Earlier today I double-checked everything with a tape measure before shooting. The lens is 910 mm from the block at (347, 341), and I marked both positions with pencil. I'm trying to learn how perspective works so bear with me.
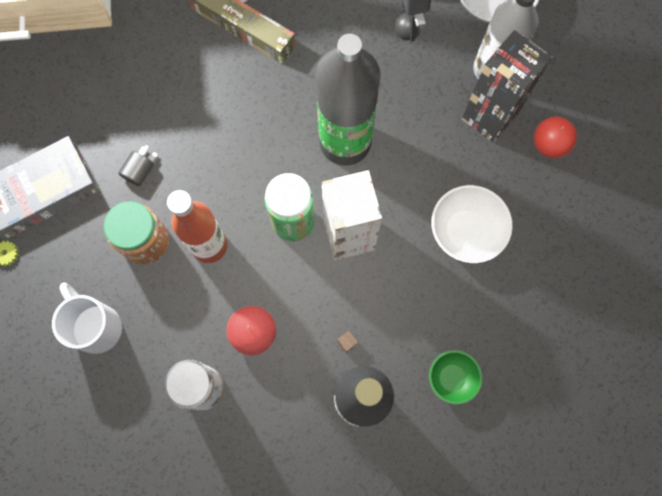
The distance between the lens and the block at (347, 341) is 910 mm.
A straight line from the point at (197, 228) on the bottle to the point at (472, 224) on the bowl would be 376 mm long.
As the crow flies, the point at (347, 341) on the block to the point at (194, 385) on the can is 207 mm.
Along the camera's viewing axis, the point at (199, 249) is 879 mm out.
